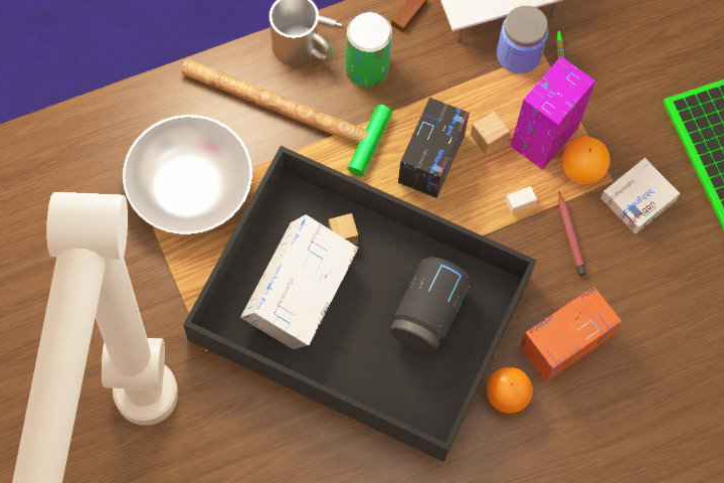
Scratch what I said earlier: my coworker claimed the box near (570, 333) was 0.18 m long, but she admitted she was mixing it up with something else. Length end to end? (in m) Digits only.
0.13
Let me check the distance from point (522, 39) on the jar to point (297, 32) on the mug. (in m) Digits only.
0.35
